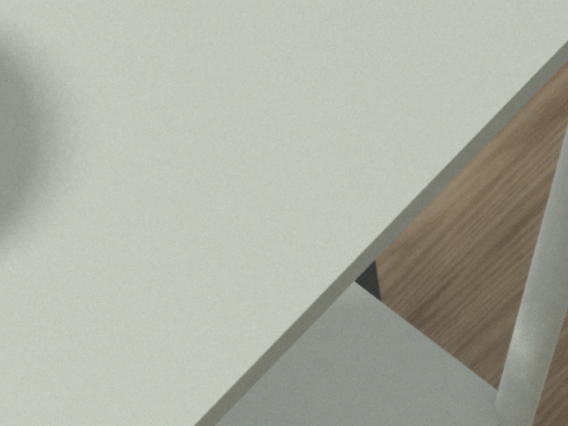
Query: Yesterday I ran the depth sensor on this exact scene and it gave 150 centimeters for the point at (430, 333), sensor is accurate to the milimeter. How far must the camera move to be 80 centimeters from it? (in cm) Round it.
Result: That comes to 70 centimeters.
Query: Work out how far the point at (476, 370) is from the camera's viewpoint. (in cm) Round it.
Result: The camera is 149 centimeters from the point at (476, 370).
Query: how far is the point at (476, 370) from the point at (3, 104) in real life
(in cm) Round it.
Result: It comes to 95 centimeters.
